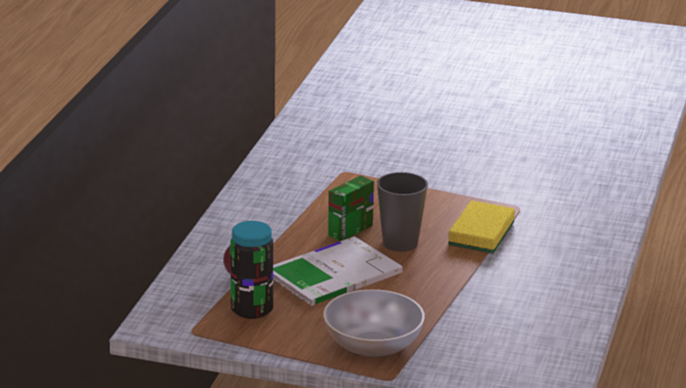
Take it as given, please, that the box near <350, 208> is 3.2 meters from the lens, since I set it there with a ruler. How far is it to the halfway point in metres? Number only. 1.6
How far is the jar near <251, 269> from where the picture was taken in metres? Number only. 3
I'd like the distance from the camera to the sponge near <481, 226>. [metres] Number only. 3.2
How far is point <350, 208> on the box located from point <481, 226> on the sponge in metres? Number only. 0.2
